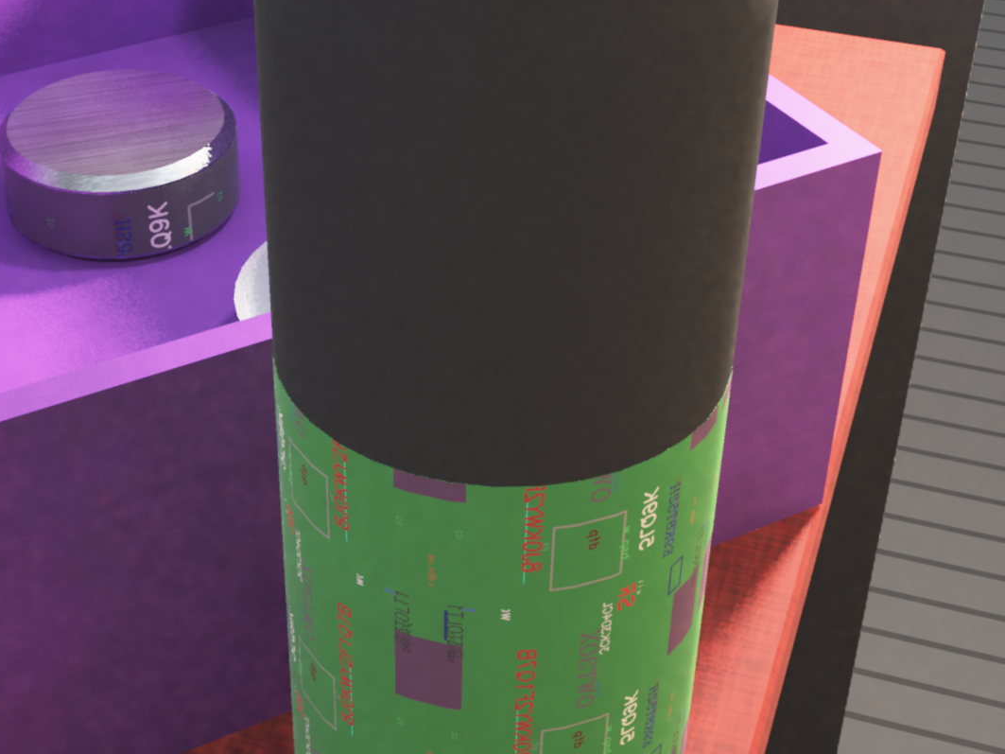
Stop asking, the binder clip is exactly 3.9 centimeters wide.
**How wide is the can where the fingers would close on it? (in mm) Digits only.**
83

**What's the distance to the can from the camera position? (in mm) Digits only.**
647

